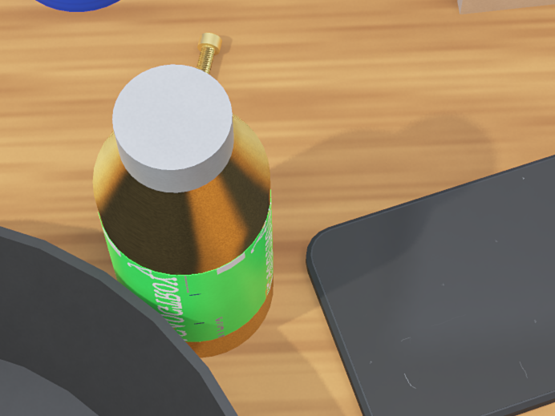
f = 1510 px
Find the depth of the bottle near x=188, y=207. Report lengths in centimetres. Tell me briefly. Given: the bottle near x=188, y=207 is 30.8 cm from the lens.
The bottle near x=188, y=207 is at a depth of 30.8 cm.

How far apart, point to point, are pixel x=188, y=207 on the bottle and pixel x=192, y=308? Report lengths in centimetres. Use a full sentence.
Measured point to point, pixel x=188, y=207 on the bottle and pixel x=192, y=308 are 4.2 cm apart.

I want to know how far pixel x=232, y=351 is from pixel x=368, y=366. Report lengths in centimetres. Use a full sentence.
The segment joining pixel x=232, y=351 and pixel x=368, y=366 has a length of 3.5 cm.

